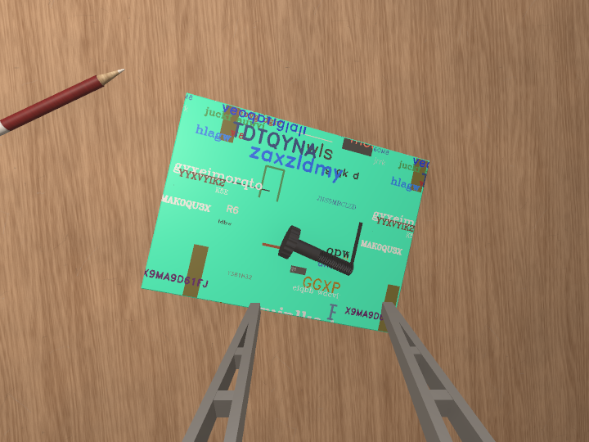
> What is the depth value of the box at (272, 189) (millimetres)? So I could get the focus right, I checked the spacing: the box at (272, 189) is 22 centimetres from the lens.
220 millimeters
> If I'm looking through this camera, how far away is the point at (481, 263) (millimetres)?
270 millimeters
